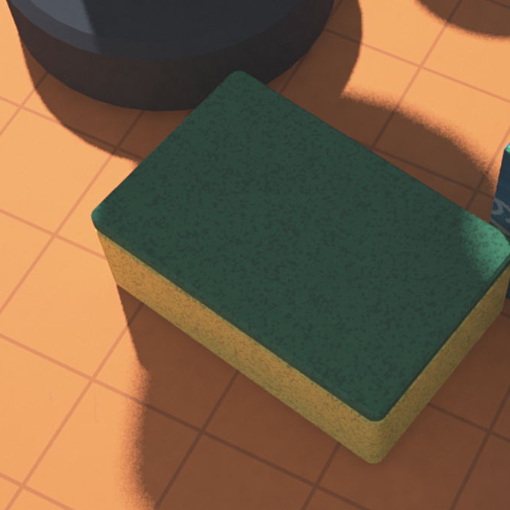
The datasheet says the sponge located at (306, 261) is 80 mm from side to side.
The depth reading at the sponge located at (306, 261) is 341 mm.
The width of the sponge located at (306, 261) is 80 mm.
